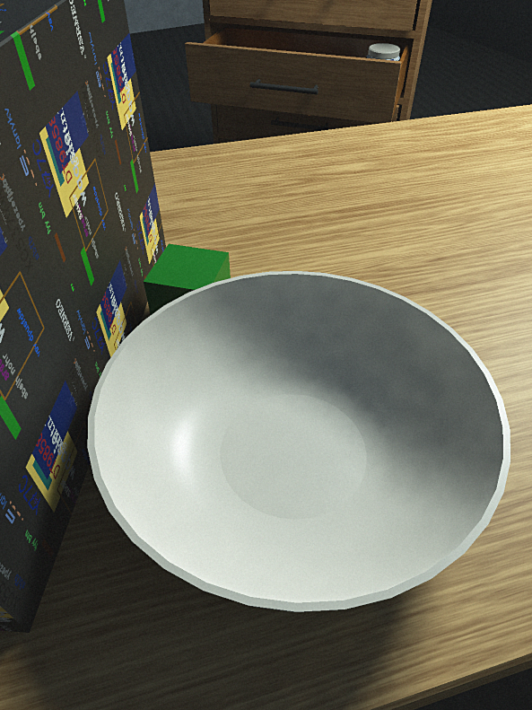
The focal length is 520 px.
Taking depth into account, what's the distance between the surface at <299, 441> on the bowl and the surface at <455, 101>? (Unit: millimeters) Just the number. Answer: 2614
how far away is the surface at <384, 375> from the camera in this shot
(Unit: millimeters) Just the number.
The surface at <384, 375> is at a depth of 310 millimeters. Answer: 310
